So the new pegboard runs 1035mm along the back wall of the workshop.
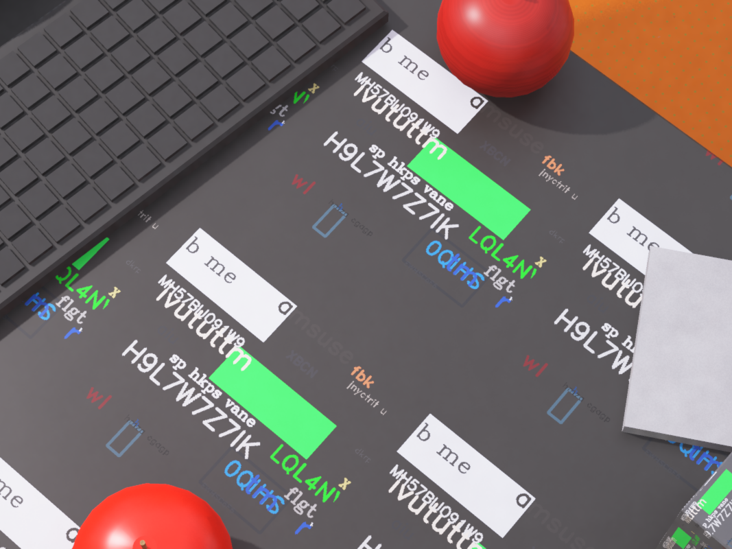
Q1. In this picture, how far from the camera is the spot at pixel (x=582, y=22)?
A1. 2123mm

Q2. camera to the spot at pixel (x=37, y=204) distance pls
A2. 986mm

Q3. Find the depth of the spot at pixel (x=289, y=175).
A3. 1012mm

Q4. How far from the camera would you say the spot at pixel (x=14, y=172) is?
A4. 993mm

